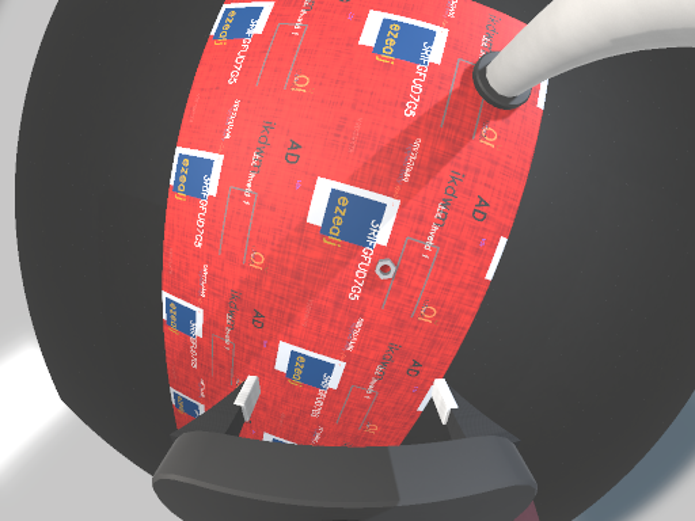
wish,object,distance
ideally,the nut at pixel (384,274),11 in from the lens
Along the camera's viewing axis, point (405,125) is 13.7 in out.
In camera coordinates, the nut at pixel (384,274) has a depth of 15.7 in.
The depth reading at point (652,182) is 36.9 in.
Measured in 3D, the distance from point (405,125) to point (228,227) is 12.1 in.
